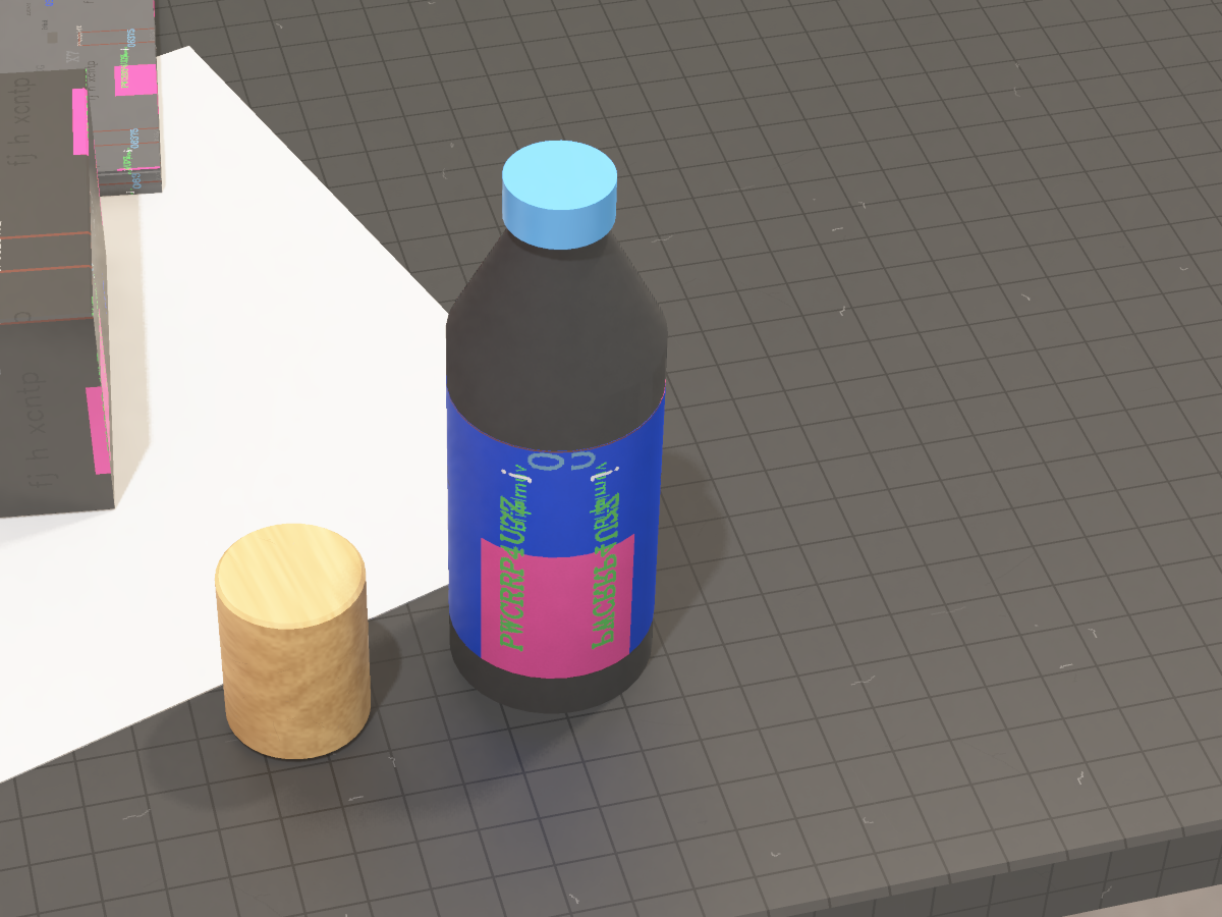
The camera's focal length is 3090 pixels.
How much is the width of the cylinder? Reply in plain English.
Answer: The width of the cylinder is 1.6 inches.
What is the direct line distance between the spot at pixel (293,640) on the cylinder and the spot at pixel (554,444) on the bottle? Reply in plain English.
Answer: Going straight from the spot at pixel (293,640) on the cylinder to the spot at pixel (554,444) on the bottle covers 3.6 inches.
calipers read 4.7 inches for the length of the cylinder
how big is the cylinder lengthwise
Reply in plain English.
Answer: The overall length of the cylinder works out to 4.7 inches.
